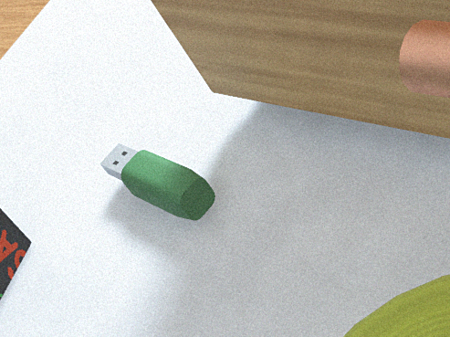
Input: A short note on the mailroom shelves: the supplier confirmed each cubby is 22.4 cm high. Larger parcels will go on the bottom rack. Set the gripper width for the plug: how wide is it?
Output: 1.2 cm
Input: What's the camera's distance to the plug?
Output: 26.2 cm
